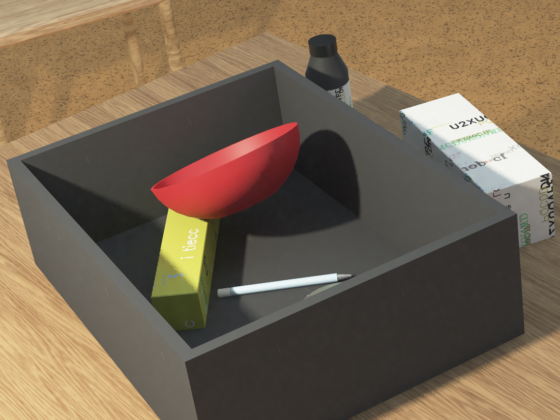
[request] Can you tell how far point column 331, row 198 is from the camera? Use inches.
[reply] 54.9in
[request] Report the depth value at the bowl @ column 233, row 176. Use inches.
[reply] 48.4in
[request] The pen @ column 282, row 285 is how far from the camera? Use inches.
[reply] 49.8in
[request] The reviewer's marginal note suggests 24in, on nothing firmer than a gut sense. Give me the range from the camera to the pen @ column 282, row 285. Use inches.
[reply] 49.8in
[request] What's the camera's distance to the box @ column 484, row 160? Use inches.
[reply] 50.7in
